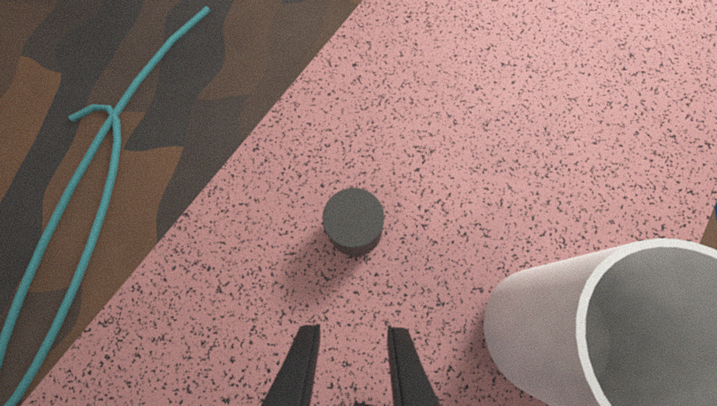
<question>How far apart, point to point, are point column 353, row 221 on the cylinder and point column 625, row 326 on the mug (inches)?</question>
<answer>Roughly 6.3 inches</answer>
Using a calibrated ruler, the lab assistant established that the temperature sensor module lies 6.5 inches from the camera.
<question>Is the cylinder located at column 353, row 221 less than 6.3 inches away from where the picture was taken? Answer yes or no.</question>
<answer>No</answer>
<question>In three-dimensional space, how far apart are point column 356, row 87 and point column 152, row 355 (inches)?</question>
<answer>Roughly 8.9 inches</answer>
